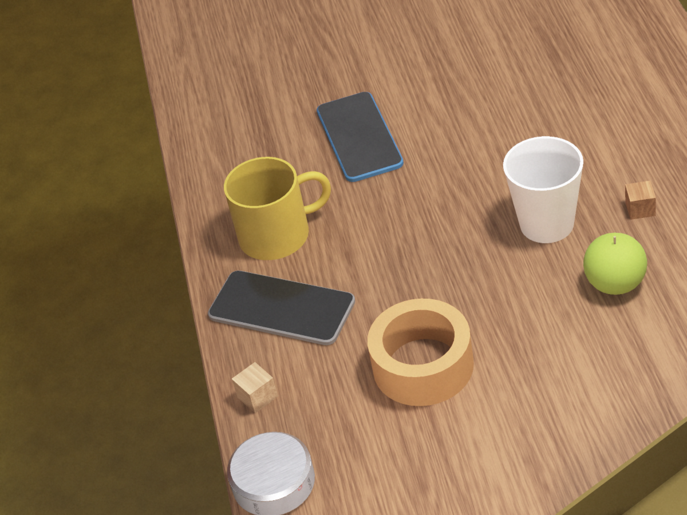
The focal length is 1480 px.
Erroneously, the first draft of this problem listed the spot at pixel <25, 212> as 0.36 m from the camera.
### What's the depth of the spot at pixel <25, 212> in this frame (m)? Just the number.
3.25

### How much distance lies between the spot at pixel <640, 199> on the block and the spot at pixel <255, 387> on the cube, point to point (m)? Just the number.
0.49

